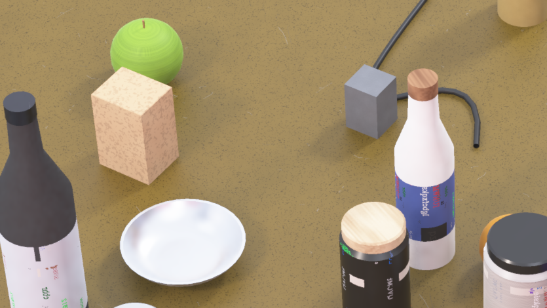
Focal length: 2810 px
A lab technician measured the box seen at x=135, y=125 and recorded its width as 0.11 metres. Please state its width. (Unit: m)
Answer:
0.11 metres
